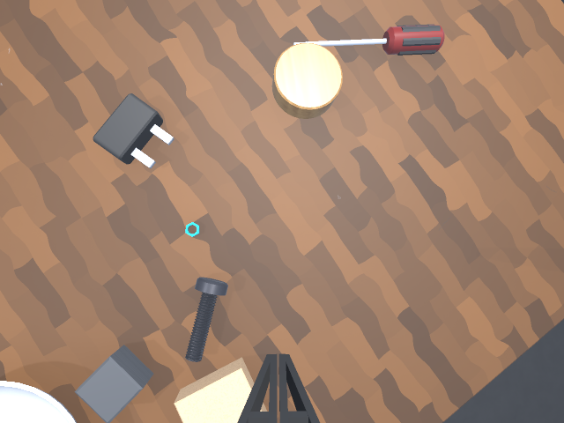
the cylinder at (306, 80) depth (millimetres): 271
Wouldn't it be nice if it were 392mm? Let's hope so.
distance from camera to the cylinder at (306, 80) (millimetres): 271
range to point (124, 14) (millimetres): 286
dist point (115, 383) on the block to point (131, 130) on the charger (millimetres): 169
